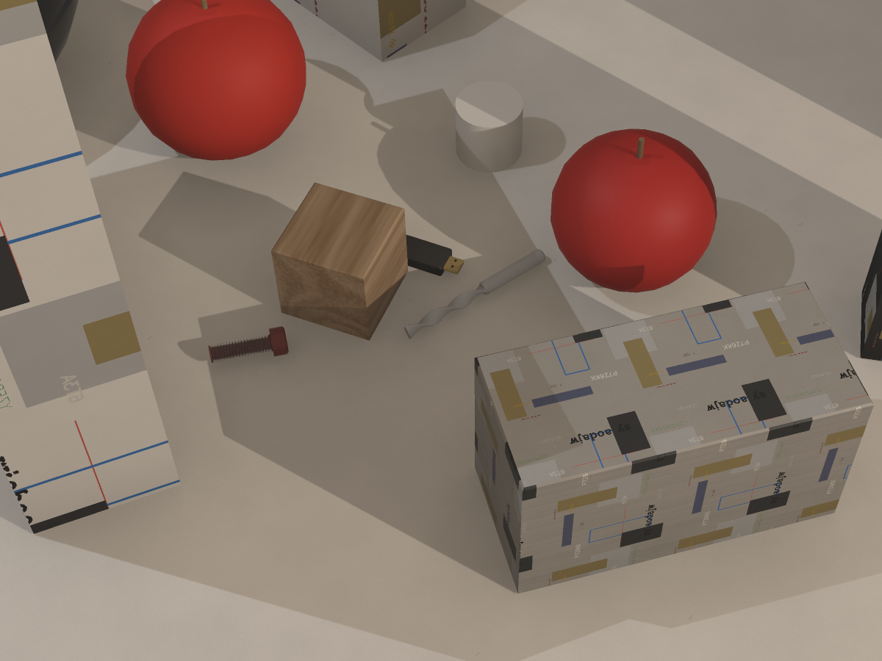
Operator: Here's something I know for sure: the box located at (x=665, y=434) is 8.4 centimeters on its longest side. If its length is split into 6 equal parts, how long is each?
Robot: That would be 1.4 centimeters.
